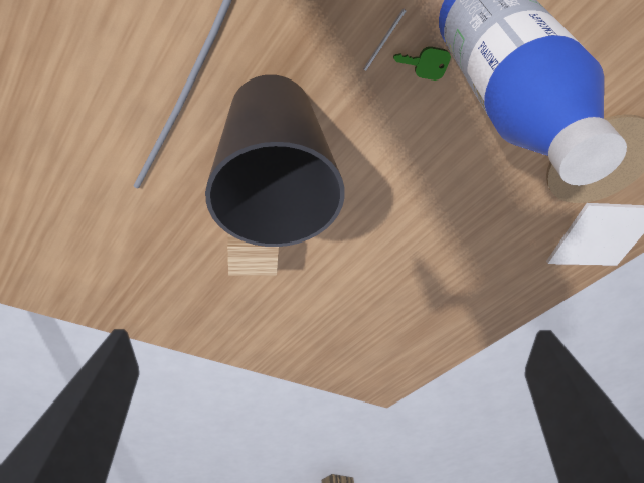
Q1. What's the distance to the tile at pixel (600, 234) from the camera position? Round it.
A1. About 53 centimetres

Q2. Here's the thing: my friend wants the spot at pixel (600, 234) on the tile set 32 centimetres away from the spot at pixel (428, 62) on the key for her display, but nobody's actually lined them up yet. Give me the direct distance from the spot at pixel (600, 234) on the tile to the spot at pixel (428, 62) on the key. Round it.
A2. About 29 centimetres

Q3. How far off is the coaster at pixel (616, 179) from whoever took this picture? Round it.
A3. About 47 centimetres

